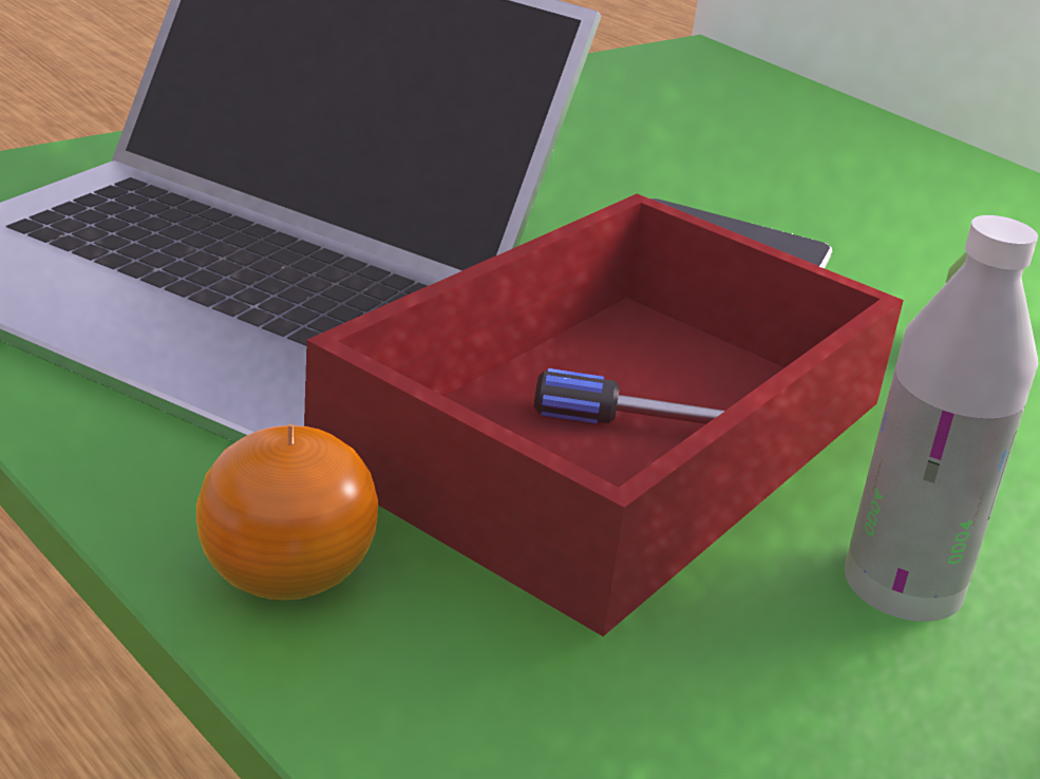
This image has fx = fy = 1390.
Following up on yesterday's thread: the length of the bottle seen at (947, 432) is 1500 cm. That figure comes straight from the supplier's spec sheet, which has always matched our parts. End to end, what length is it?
About 20.8 cm, going by the photo. Is 1500 cm a typo?

